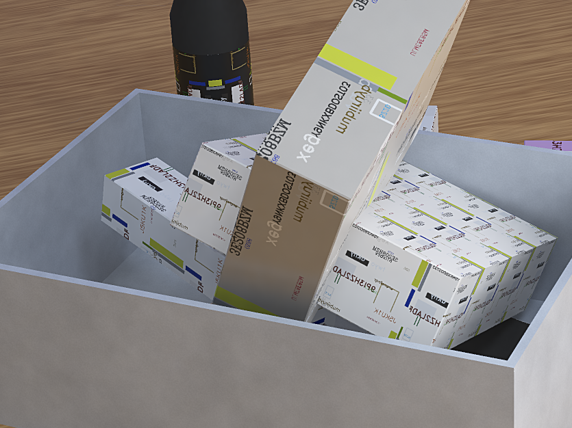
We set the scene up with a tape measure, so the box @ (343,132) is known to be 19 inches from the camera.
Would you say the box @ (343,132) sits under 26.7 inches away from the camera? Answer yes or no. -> yes
